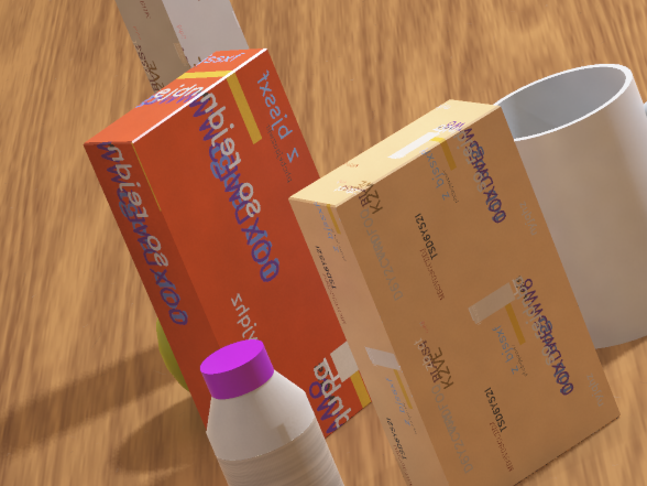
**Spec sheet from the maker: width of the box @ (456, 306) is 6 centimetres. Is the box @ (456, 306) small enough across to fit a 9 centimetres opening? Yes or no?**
yes

